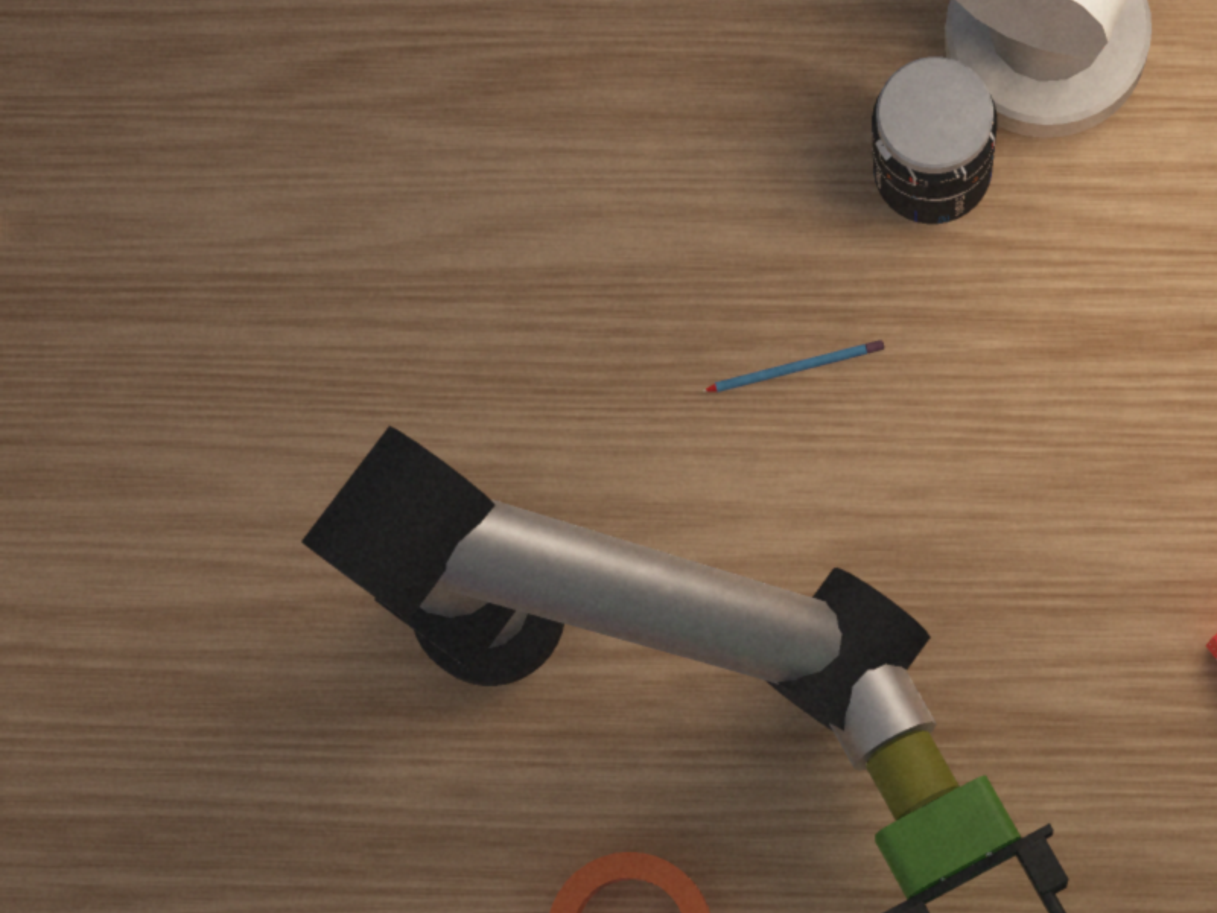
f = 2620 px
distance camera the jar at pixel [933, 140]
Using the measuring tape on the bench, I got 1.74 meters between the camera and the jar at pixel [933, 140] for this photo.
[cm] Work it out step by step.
Distance = 174.0 cm, as given
Answer: 174.0 cm
